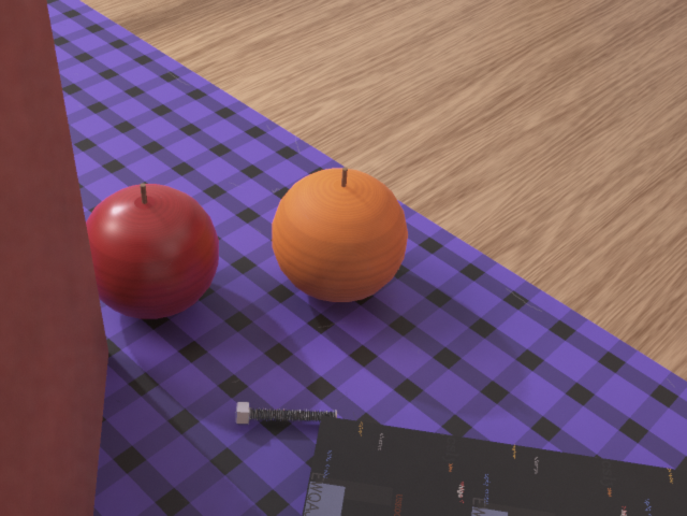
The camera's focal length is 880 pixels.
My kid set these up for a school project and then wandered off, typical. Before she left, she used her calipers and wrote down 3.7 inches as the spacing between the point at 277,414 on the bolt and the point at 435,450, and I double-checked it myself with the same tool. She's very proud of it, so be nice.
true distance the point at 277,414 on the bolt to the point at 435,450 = 3.7 inches
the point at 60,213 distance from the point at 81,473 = 5.1 inches
